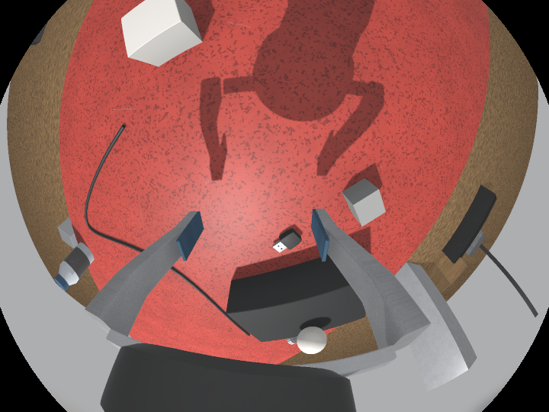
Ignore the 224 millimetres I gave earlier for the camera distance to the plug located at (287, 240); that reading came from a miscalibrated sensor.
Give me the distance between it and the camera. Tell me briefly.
In camera coordinates, the plug located at (287, 240) has a depth of 189 millimetres.
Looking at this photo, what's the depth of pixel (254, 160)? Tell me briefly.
The distance between the lens and pixel (254, 160) is 157 millimetres.
